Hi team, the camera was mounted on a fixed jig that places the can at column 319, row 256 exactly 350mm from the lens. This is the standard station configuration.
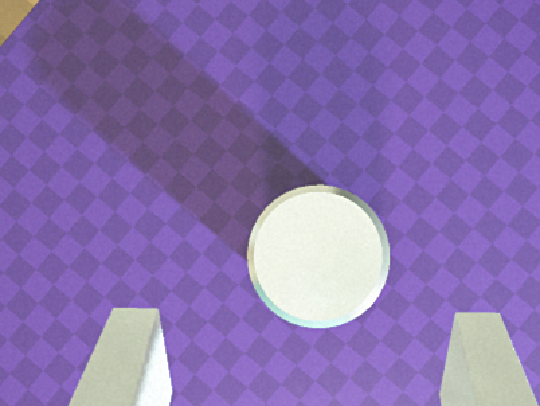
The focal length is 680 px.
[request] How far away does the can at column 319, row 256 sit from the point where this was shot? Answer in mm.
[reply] 350 millimeters
